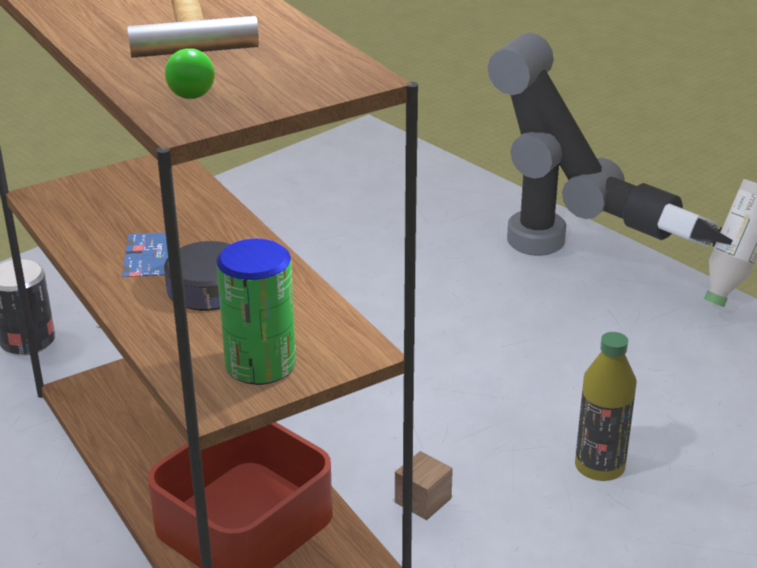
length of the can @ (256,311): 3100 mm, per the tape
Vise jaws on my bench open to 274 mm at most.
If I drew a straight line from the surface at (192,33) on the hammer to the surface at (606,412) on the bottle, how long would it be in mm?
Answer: 653 mm
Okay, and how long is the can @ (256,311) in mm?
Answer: I think there's been a mix-up: it looks like 134 mm, not 3100 mm.
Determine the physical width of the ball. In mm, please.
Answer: 38 mm
